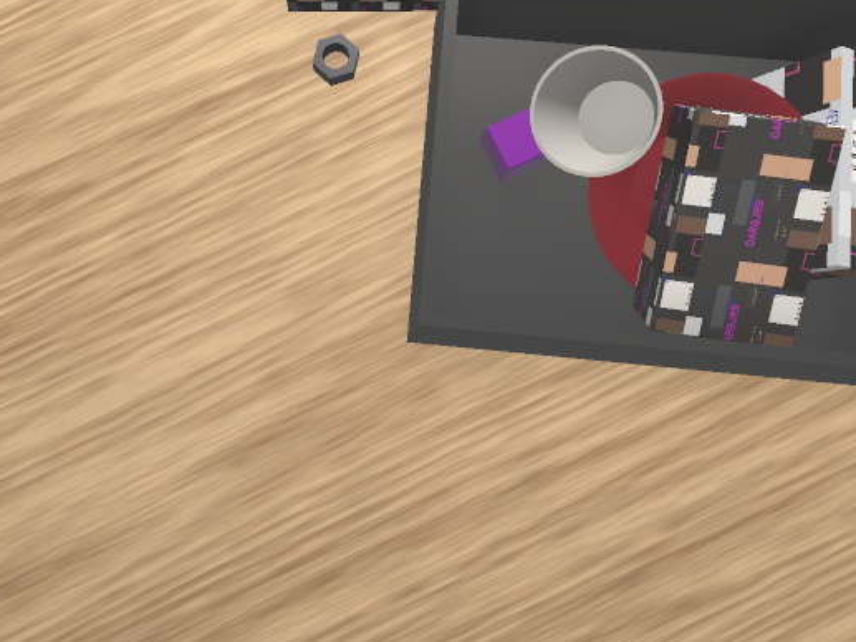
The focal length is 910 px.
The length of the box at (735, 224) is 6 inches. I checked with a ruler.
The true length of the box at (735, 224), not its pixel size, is 6 inches.
